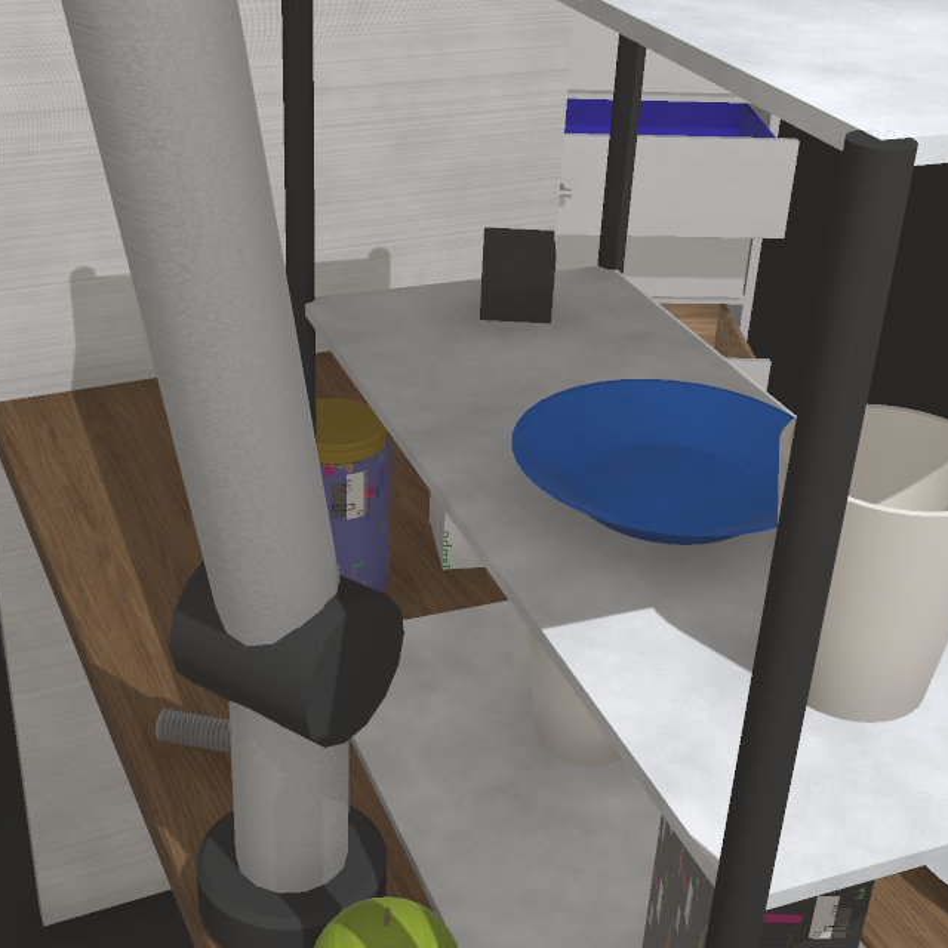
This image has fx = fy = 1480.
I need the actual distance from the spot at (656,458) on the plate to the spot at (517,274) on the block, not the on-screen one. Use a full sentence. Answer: In the real scene, the spot at (656,458) on the plate and the spot at (517,274) on the block are separated by 17.8 cm, point to point.
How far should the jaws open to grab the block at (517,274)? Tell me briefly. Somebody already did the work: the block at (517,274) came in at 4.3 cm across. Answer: The width of the block at (517,274) is 4.3 cm.
